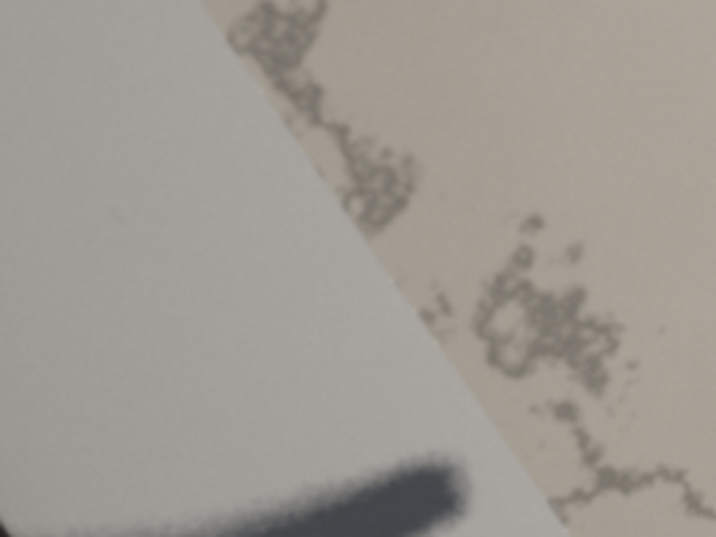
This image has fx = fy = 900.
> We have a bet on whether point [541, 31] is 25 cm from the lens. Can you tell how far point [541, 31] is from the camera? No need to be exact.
Approx. 12 cm.
